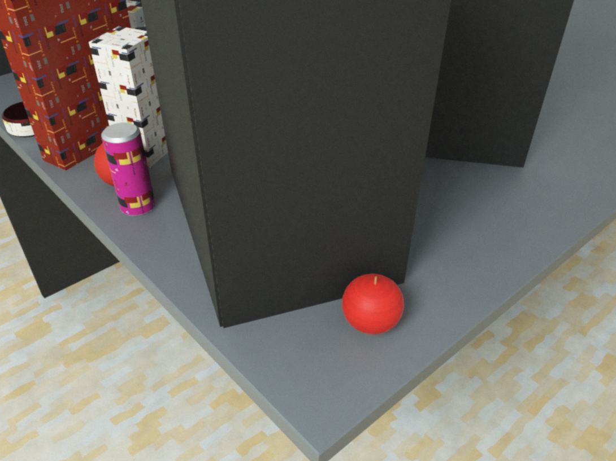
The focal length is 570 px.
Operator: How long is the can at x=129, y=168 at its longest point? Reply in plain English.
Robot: About 139 mm.
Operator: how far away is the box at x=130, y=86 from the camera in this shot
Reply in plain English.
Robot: 876 mm or so.
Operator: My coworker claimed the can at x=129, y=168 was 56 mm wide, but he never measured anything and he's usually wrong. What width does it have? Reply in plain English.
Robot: About 51 mm.
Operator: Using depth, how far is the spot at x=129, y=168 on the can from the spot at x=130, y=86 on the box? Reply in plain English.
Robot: Around 154 mm, point to point.
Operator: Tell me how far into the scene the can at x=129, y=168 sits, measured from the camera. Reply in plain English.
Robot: 809 mm from the camera.
